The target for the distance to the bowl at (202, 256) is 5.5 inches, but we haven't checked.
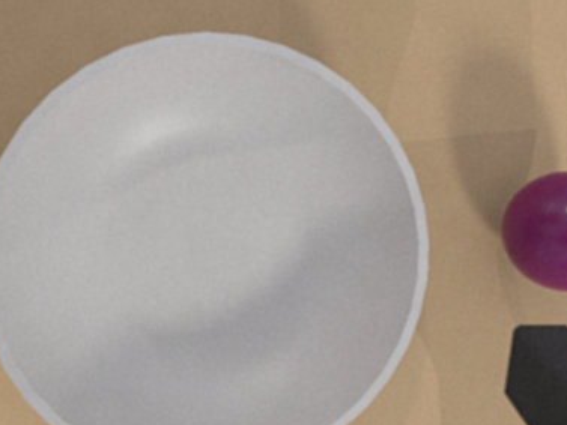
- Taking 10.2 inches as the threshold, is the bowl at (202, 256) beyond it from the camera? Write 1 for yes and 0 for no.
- 0
